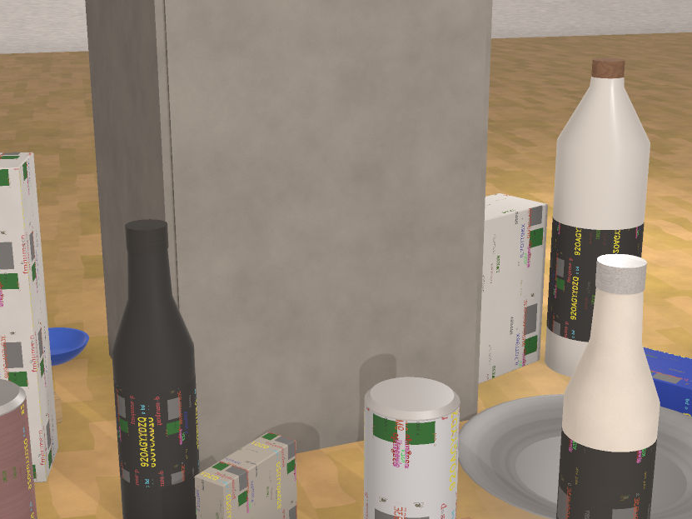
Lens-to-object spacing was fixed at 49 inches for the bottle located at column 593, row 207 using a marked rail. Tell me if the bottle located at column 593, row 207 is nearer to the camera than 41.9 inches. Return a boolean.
False
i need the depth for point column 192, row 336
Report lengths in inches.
40.8 inches
